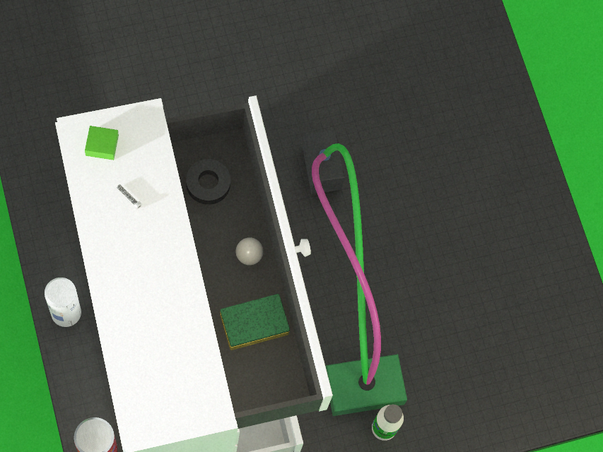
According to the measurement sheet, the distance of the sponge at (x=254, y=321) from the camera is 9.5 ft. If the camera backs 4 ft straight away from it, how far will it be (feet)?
13.5 ft
